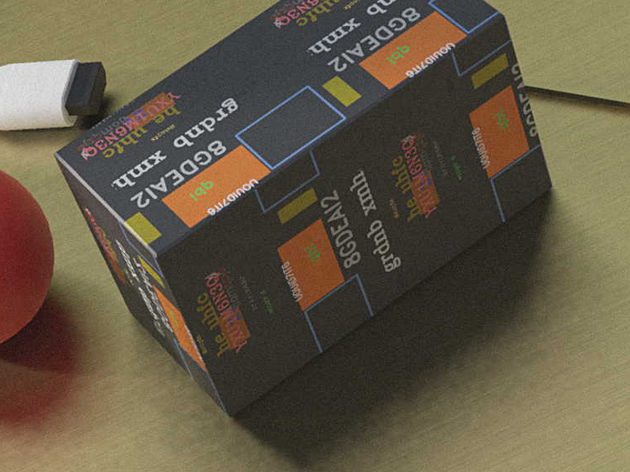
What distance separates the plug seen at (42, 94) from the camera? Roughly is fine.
Around 87 centimetres

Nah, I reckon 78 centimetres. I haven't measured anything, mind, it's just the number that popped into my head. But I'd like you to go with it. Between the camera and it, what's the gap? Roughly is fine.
Around 87 centimetres

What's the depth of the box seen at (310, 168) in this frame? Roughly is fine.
Around 73 centimetres

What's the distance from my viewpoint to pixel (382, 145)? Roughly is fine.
Around 74 centimetres

